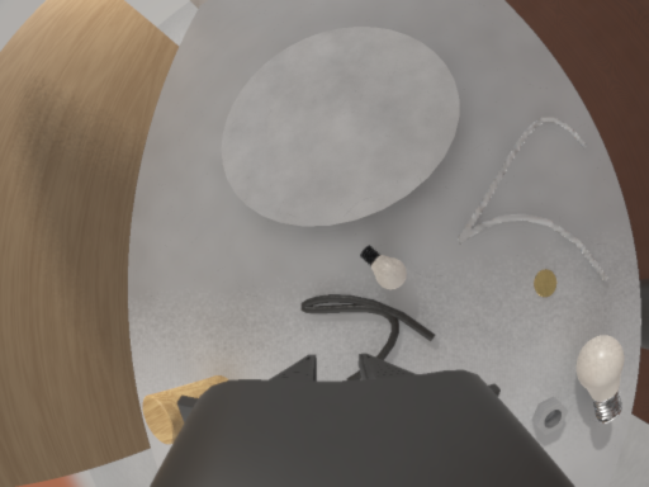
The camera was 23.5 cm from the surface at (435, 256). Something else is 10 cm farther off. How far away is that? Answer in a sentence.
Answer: That would be 33.5 cm.
